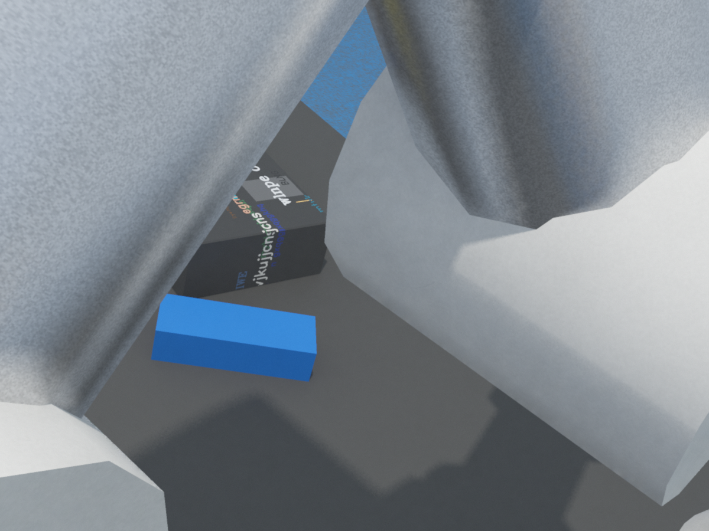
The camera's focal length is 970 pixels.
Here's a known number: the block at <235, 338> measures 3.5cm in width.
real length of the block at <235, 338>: 8cm
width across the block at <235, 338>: 3.5cm
